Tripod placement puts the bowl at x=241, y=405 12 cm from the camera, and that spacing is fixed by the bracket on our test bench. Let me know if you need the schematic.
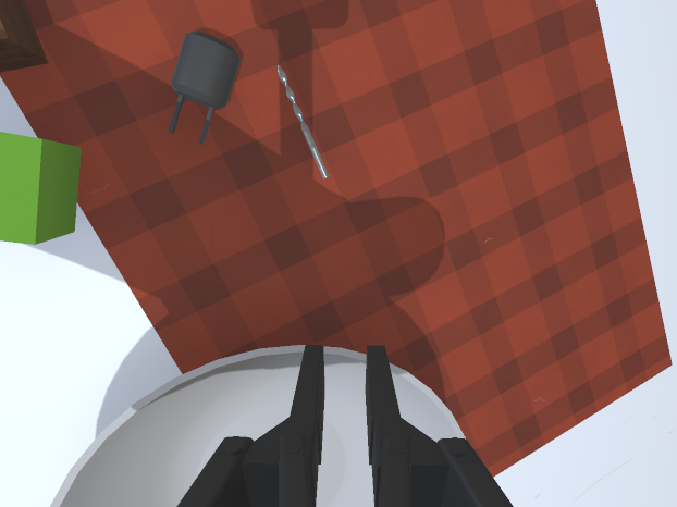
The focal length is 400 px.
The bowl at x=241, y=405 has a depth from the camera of 12 cm.
